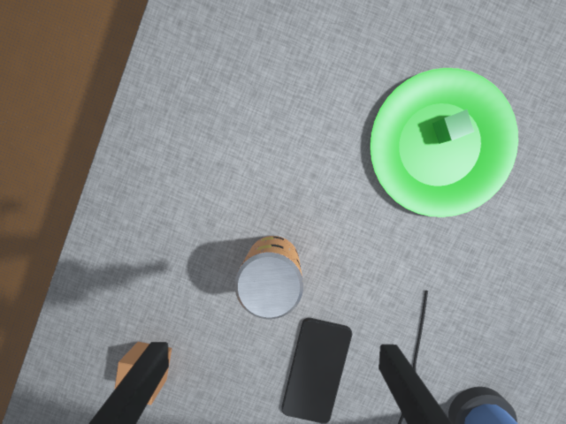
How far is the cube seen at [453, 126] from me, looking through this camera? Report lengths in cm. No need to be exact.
36
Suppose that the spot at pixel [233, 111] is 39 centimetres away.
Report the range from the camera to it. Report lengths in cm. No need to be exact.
39
